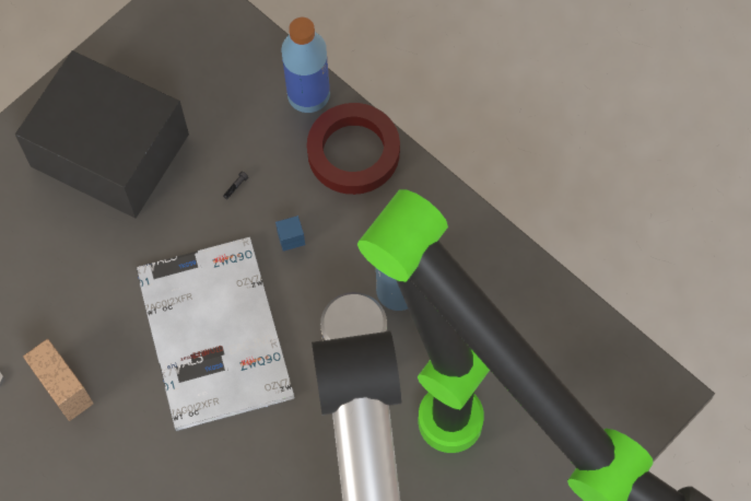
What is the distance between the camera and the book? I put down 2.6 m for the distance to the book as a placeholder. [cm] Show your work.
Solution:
Real size ≈ 14.1 cm
Endpoints: (157, 348), (272, 317)
Size in the image = sqrt((272 - 157)^2 + (348 - 317)^2) = 119 px
Focal length ≈ 1540 px
Depth = focal length * real size / size in the image = 1540 * 14.1 / 119 = 182.5 cm
